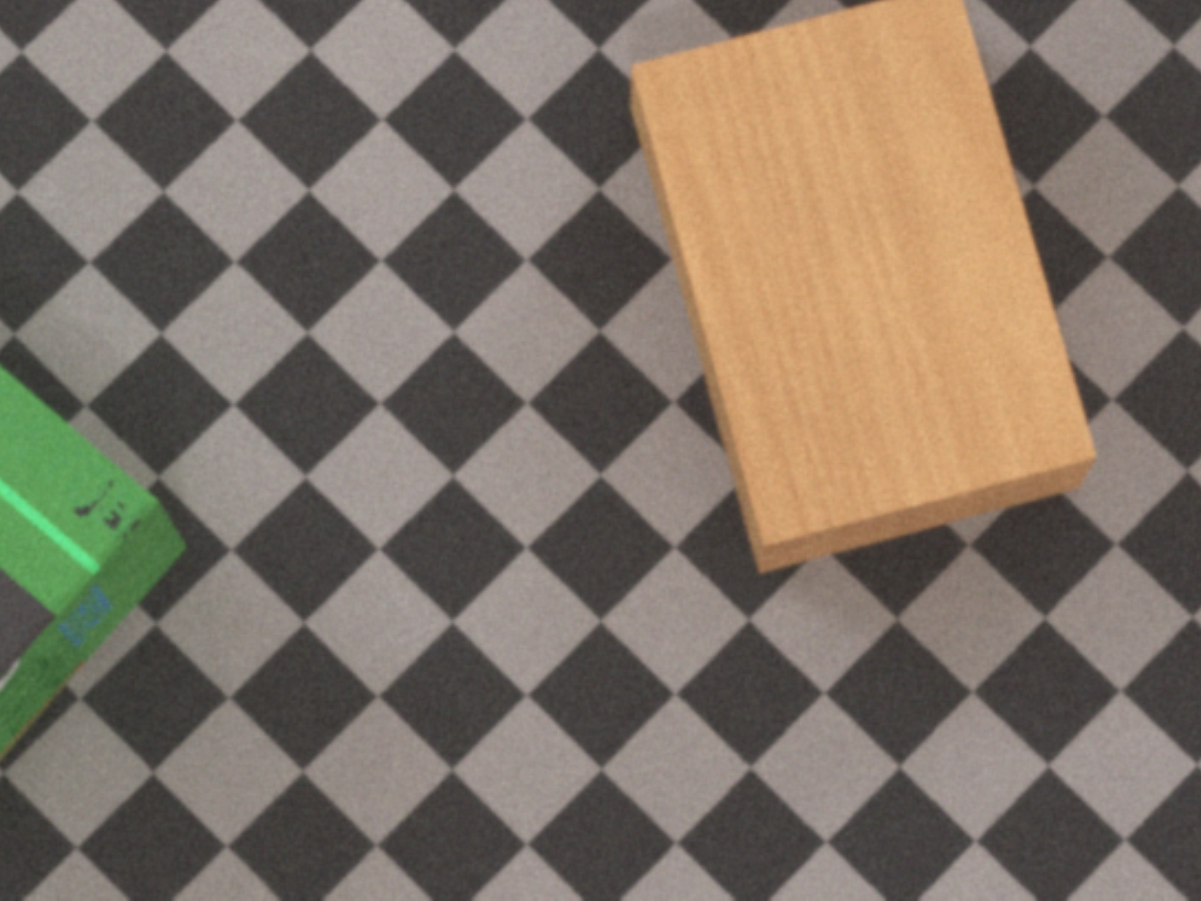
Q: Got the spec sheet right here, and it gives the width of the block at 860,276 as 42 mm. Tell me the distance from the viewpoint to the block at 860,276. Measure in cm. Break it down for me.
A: Physical size = 4.2 cm, as given
Edges: (690, 322), (1027, 229)
Size in the image = √((1027 - 690)² + (322 - 229)²) = 350 px
Focal length ≈ 4650 px
Depth = focal length × physical size / size in the image = 4650 × 4.2 / 350 = 55.8 cm
